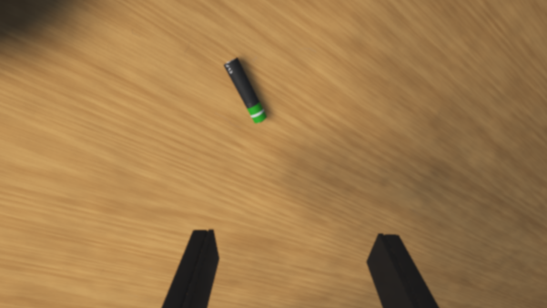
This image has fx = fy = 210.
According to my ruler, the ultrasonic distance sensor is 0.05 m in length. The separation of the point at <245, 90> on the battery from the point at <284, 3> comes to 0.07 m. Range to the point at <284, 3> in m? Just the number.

0.16

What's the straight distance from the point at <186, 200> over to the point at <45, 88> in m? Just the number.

0.14

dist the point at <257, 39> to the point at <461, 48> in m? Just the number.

0.19

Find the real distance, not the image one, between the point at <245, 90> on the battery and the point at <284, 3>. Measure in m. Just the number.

0.07

